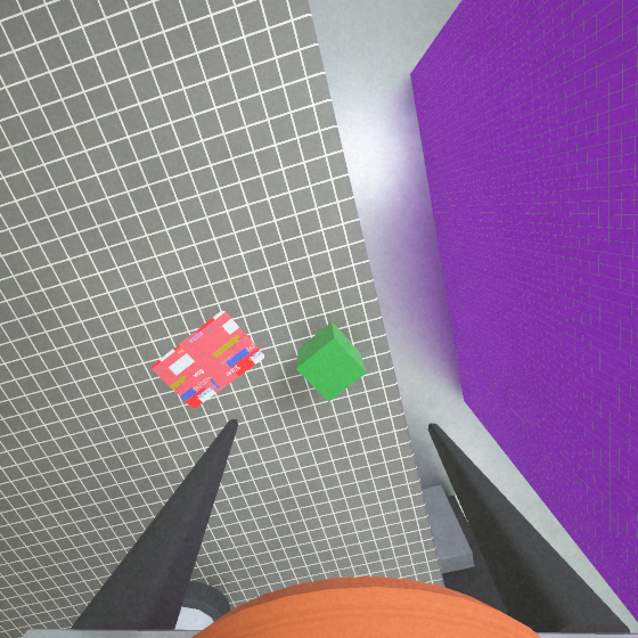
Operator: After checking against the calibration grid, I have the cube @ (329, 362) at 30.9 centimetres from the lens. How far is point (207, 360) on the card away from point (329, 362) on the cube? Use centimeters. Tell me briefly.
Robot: It comes to 14 centimetres.
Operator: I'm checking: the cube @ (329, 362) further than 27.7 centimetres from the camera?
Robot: Yes
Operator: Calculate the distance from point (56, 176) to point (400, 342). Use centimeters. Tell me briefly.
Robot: It comes to 147 centimetres.
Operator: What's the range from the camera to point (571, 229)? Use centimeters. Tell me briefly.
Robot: It's 66.2 centimetres away.
